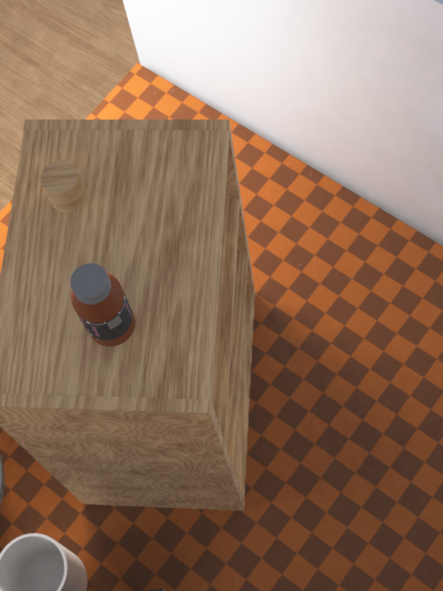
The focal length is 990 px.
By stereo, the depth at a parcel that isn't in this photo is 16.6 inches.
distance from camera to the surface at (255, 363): 49.7 inches
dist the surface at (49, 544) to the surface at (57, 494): 3.3 inches
